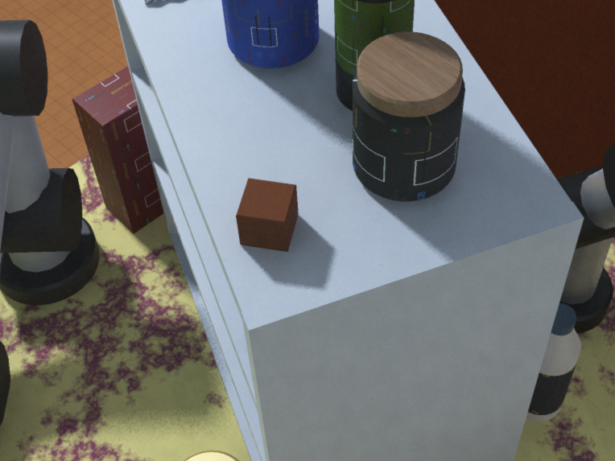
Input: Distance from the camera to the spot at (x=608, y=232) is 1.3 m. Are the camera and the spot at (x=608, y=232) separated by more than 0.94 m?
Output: Yes.
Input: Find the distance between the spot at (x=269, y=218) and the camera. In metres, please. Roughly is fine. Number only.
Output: 0.88
